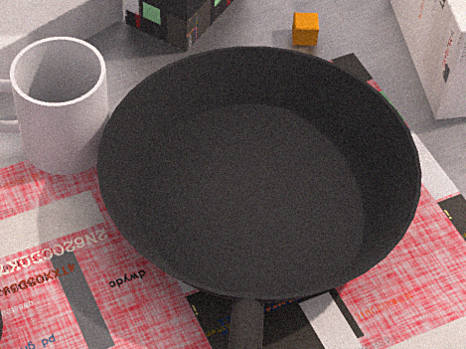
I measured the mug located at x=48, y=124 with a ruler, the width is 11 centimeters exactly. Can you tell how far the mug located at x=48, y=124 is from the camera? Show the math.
Physical size = 11.0 cm (given)
Endpoints: (11, 66), (102, 135)
Size in pixels = √((102 − 11)² + (135 − 66)²) = 114 px
Focal length ≈ 1050 px
Distance from the camera = focal length × physical size ÷ size in pixels = 1050 × 11.0 ÷ 114 = 101.3 cm
